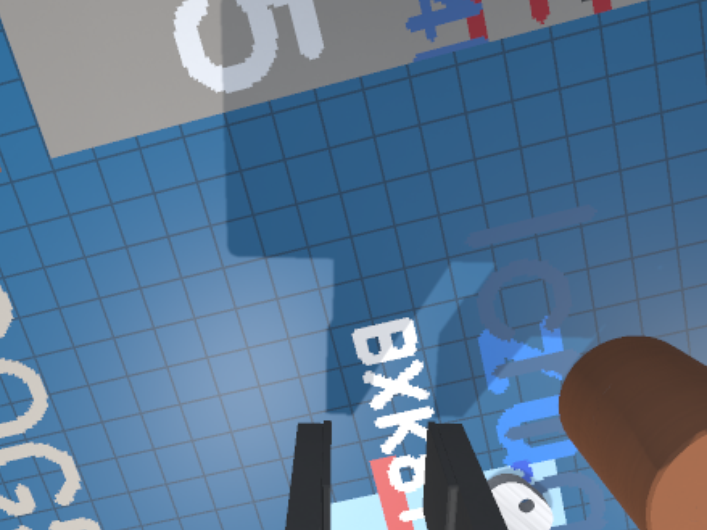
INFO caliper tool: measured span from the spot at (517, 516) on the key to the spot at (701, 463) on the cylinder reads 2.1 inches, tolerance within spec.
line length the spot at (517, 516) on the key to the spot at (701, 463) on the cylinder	2.1 inches
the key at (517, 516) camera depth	5.1 inches
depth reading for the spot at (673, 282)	4.7 inches
